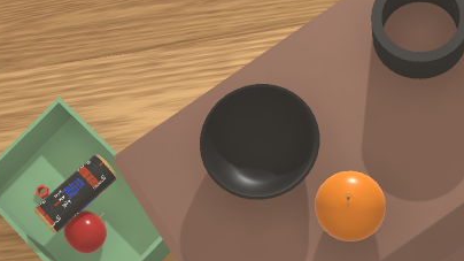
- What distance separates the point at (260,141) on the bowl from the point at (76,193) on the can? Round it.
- 0.58 m
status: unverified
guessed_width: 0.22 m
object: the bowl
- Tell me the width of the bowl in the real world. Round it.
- 0.12 m
